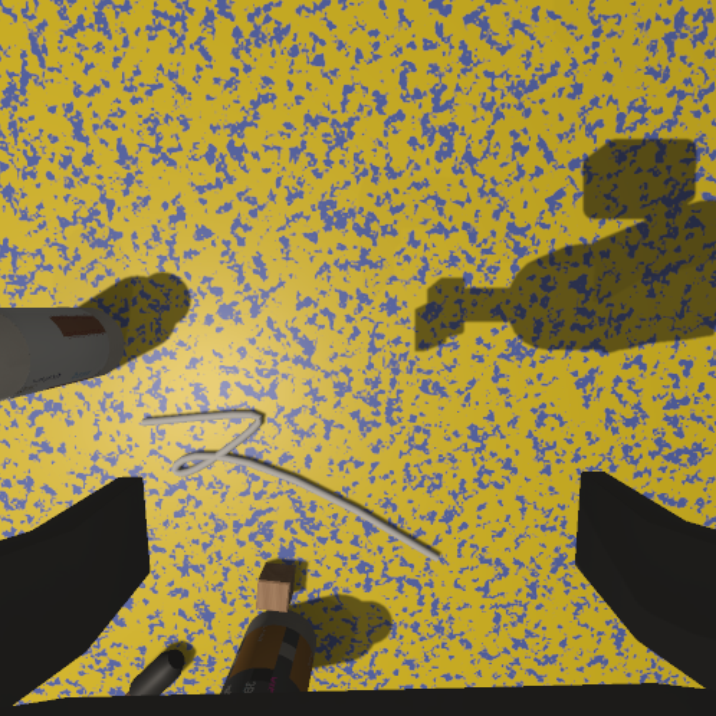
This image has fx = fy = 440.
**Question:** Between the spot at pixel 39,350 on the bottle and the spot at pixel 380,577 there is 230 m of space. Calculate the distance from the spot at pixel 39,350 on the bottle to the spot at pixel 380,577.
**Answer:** I think there's been a mix-up: it looks like 230 mm, not 230 m.

